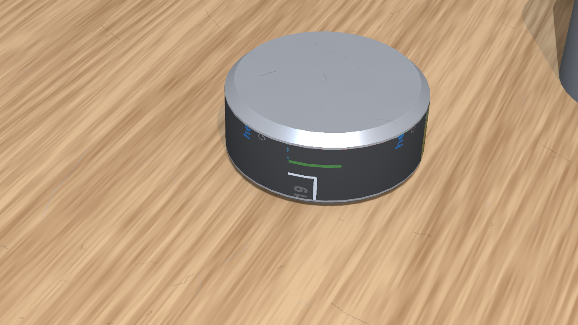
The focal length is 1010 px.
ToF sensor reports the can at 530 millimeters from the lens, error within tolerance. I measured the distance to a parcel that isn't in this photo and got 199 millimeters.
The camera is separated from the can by 530 millimeters.
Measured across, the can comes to 110 millimeters.
